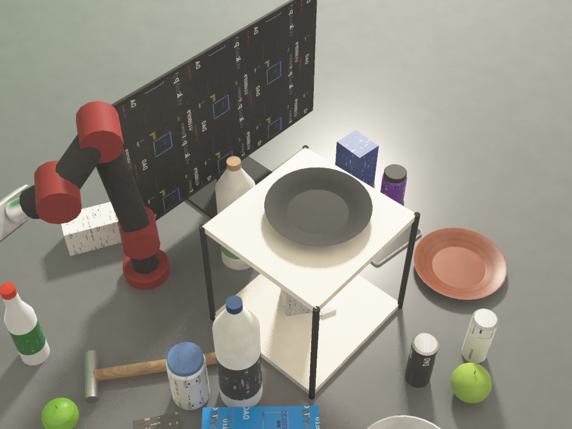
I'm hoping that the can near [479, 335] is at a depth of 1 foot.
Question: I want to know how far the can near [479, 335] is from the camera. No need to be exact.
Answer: 5 feet

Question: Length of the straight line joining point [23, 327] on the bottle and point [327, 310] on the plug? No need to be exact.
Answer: 2 feet

